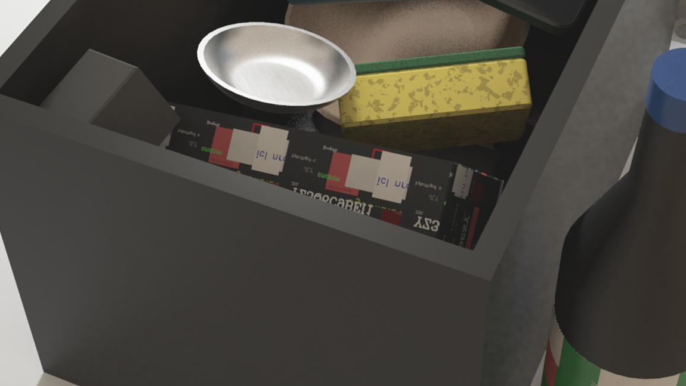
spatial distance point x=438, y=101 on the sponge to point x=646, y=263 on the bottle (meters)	0.193
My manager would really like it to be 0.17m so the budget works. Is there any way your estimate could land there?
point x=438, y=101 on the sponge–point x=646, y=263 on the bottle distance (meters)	0.193
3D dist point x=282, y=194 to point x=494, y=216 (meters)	0.092
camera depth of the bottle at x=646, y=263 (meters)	0.588
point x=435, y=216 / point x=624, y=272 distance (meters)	0.099
